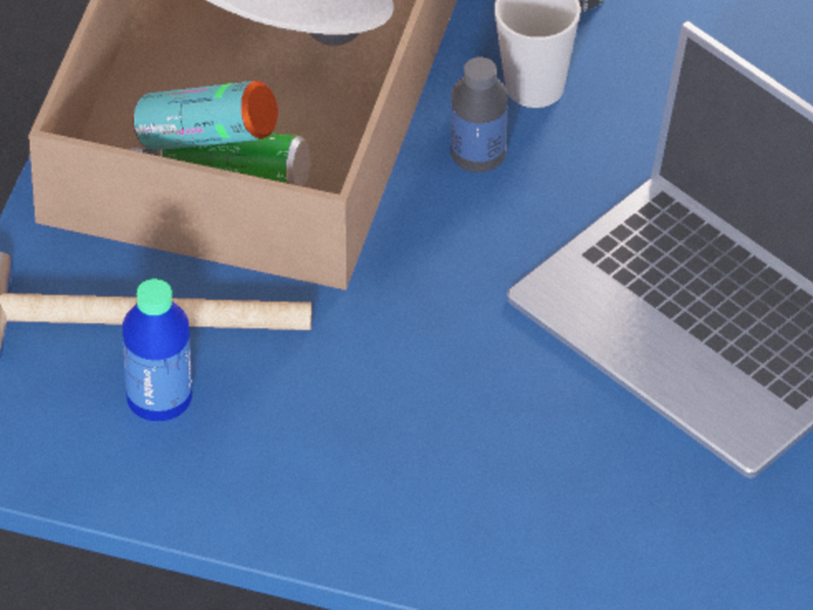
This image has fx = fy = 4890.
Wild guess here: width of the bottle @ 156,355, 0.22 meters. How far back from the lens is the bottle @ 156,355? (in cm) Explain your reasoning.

True span ≈ 5.7 cm
Opposite edges: (125, 351), (189, 349)
Apparent span = sqrt((189 - 125)^2 + (351 - 349)^2) = 64 px
Distance from the camera = focal length * true span / apparent span = 4890 * 5.7 / 64 = 435.5 cm
